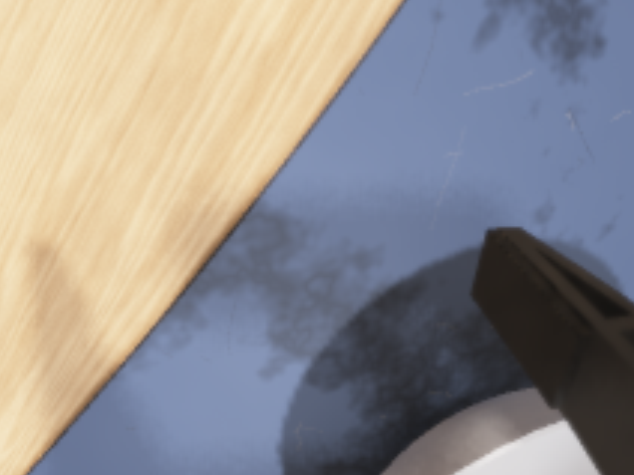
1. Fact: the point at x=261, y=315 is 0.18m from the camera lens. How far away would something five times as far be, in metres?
0.9m
